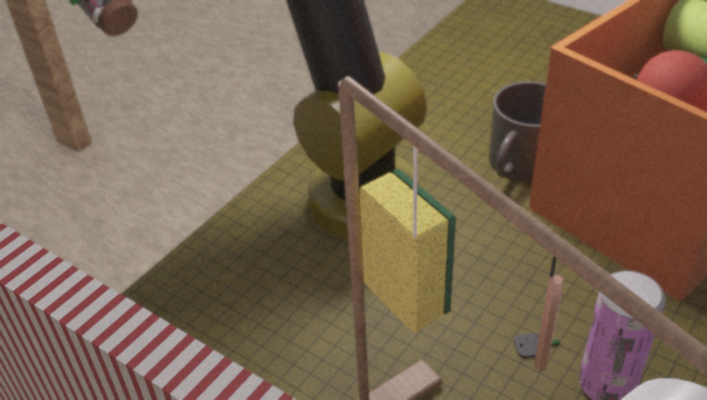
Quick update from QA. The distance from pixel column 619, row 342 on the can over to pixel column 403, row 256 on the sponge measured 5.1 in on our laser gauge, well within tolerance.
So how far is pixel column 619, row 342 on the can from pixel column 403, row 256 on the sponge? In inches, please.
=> 5.1
